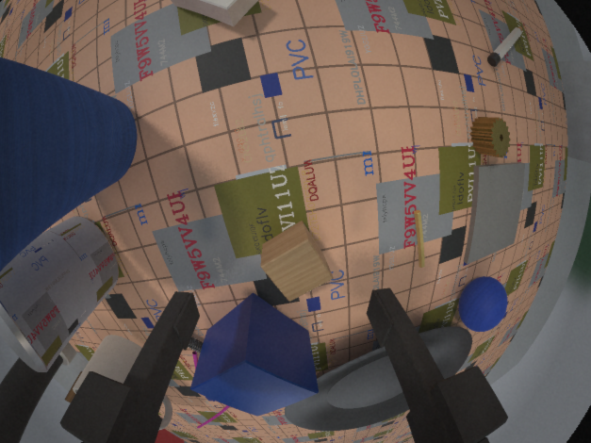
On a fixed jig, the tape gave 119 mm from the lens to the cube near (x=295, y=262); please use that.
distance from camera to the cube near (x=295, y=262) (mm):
119
